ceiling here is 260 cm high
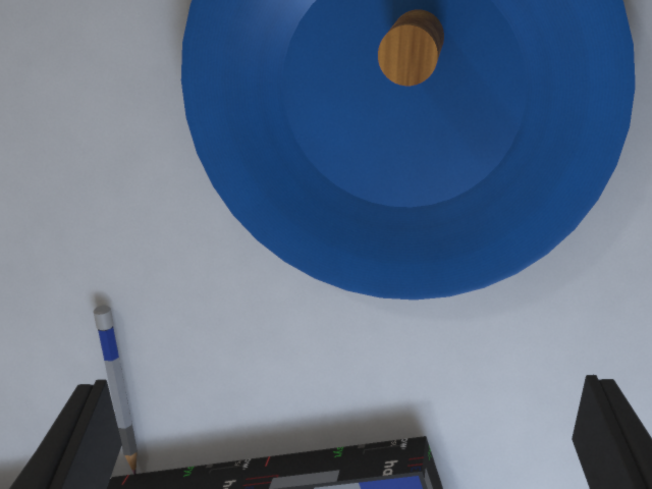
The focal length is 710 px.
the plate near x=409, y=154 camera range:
29.9 cm
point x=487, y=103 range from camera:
28.3 cm
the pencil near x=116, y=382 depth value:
38.3 cm
